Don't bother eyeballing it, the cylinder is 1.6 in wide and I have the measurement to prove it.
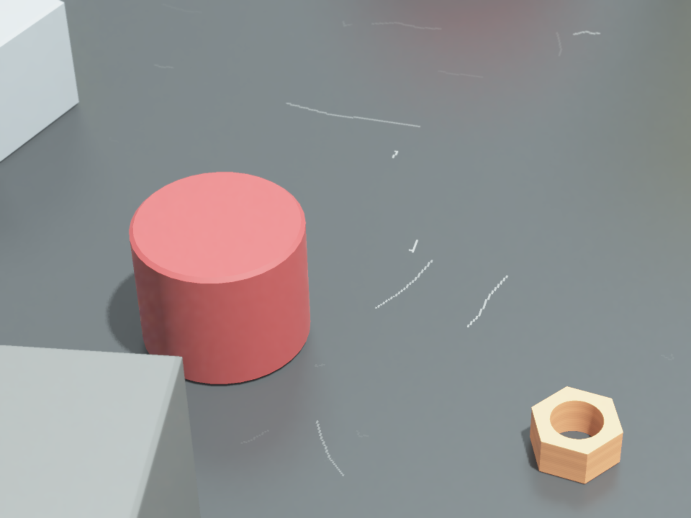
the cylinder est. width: 1.6 in
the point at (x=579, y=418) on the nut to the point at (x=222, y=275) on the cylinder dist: 3.5 in
